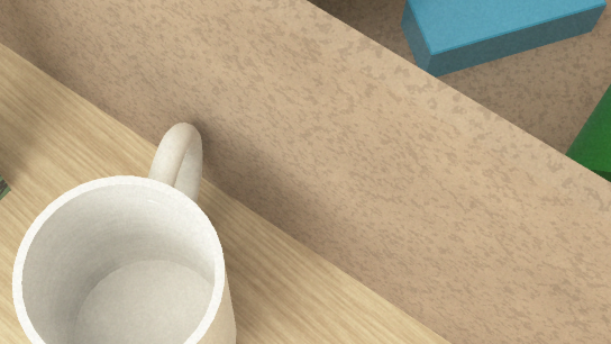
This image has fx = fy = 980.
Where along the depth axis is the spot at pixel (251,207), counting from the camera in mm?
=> 416 millimetres
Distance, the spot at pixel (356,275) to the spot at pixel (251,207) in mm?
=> 53 millimetres
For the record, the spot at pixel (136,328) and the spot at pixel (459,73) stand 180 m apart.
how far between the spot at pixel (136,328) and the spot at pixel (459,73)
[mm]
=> It looks closer to 180 millimetres, so I'd double-check that 180 m.
